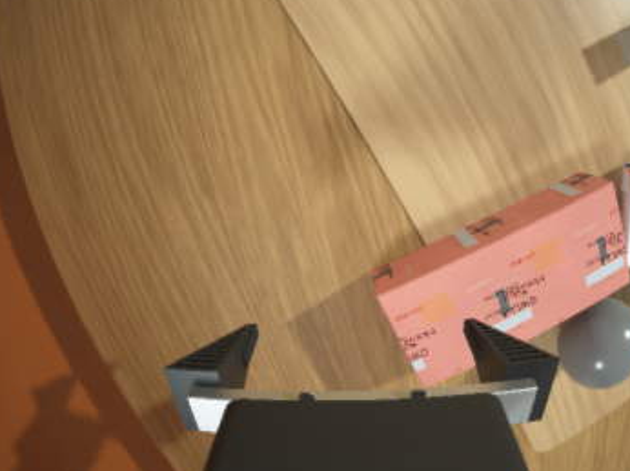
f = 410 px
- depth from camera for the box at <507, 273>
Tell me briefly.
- Depth: 8.2 inches.
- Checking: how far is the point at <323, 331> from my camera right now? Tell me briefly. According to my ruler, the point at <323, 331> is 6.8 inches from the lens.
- That's 6.8 inches.
